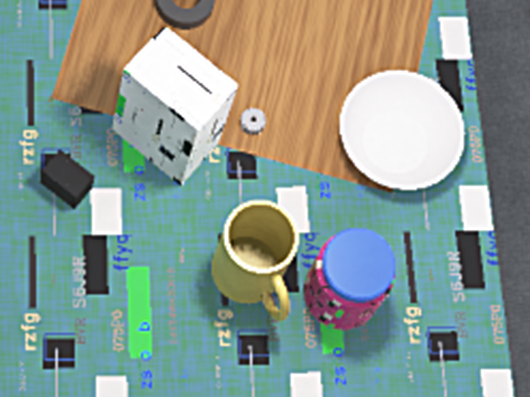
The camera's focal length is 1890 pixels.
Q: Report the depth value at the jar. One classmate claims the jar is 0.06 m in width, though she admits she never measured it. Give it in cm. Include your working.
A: True span ~ 7.5 cm
Edges: (314, 261), (385, 296)
Span in pixels = sqrt((385 - 314)**2 + (296 - 261)**2) = 79 px
Depth = focal length * true span / span in pixels = 1890 * 7.5 / 79 = 179.4 cm
